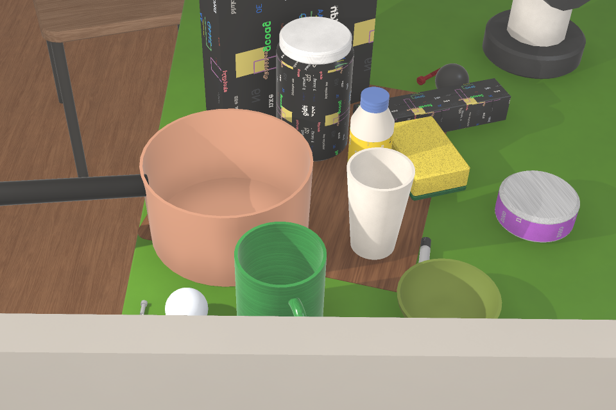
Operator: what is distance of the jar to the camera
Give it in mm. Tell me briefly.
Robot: Roughly 903 millimeters from the viewpoint.
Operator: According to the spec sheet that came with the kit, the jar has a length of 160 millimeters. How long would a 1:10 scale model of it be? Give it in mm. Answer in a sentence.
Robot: That would be 16 millimeters.
